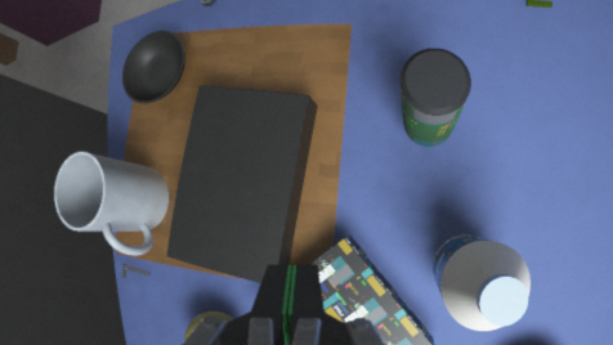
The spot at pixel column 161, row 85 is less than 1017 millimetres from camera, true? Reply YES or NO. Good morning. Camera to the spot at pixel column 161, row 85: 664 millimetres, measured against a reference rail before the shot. YES.
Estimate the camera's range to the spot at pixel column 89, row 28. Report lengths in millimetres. 2379 millimetres.
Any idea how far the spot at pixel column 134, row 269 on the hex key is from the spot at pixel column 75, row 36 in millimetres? 2499 millimetres.
